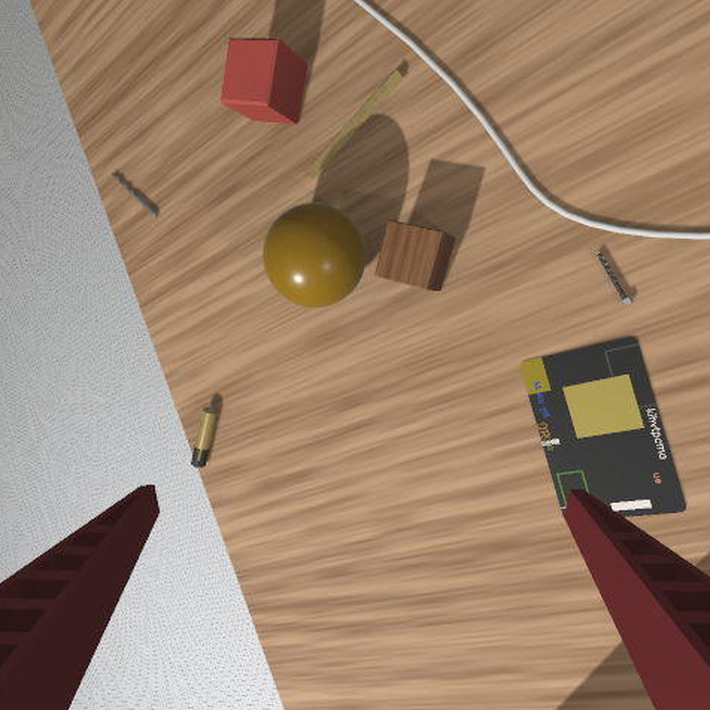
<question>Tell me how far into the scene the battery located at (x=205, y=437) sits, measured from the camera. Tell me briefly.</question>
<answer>Estimated at 33.6 centimetres.</answer>
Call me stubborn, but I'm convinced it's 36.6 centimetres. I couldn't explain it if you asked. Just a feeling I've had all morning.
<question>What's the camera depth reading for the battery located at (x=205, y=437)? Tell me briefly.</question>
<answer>Depth: 33.6 centimetres.</answer>
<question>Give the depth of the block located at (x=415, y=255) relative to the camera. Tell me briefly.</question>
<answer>Somewhere near 24 centimetres.</answer>
